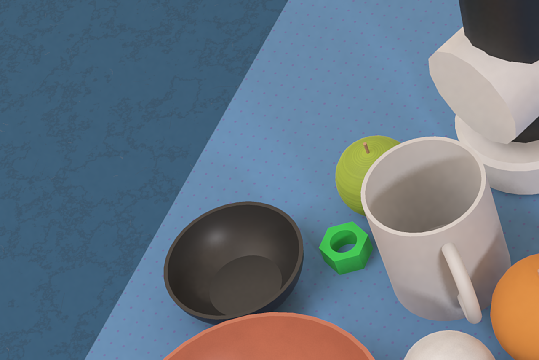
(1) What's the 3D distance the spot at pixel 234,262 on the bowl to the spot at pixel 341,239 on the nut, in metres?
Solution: 0.08
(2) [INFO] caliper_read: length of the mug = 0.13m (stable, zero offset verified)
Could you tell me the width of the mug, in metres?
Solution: 0.08
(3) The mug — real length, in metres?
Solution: 0.13
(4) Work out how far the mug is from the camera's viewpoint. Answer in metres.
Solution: 1.33
